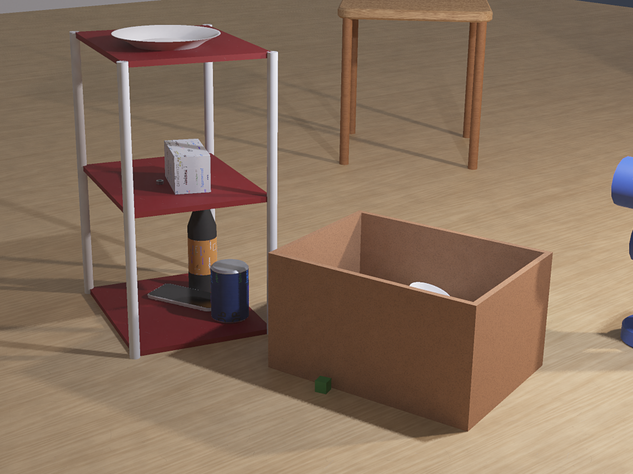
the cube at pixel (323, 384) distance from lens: 1.89 m
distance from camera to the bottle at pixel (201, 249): 2.26 m
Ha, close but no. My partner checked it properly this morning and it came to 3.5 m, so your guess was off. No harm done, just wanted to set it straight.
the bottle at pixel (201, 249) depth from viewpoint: 3.5 m
